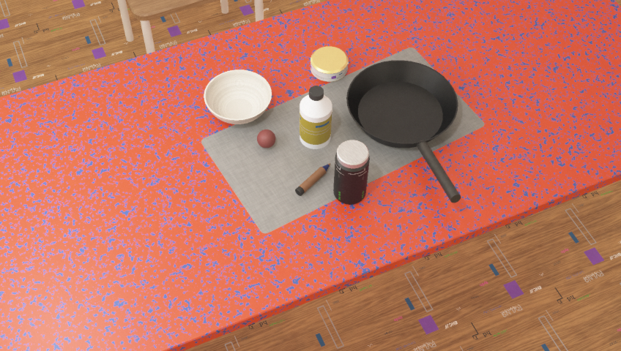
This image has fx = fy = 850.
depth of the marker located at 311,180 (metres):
1.74
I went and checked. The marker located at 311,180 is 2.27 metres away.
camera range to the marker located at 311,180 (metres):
2.27
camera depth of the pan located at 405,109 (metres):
2.45
